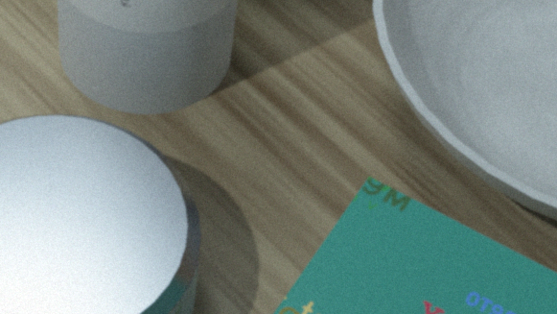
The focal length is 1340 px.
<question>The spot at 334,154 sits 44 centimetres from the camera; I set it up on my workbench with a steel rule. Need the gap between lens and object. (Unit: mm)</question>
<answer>440 mm</answer>
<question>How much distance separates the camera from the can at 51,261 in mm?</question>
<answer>Approximately 362 mm</answer>
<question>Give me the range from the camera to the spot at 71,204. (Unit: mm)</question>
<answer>Approximately 375 mm</answer>
